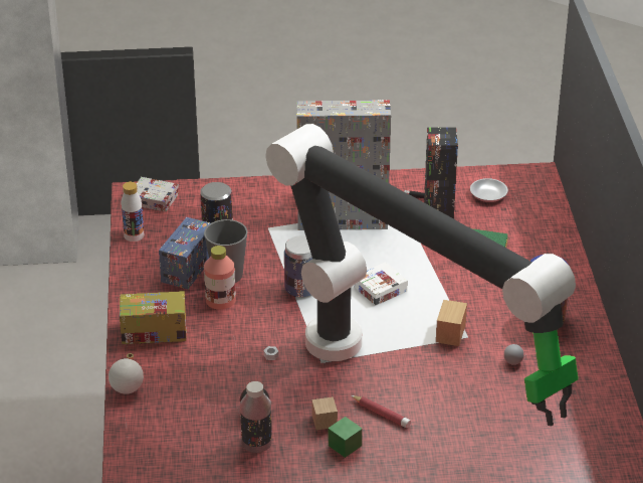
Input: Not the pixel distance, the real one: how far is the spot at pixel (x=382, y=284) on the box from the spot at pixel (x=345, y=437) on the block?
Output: about 47 centimetres
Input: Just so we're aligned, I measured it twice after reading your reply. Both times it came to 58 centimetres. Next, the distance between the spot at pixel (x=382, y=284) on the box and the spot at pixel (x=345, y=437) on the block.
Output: 58 centimetres
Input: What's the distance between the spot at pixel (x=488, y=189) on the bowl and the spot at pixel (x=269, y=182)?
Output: about 60 centimetres
